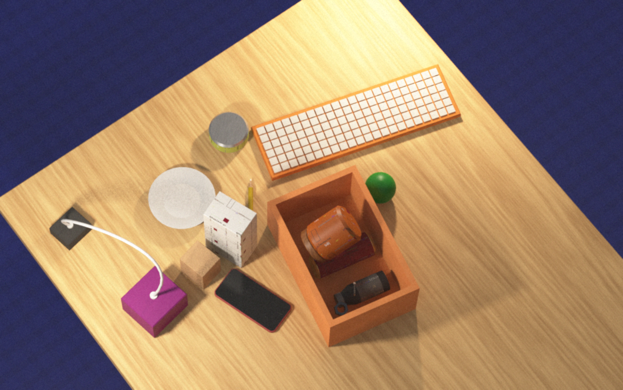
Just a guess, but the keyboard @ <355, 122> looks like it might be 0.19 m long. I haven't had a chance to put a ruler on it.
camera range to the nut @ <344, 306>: 4.17 m
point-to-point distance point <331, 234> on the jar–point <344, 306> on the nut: 0.16 m
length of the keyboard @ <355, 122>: 0.43 m
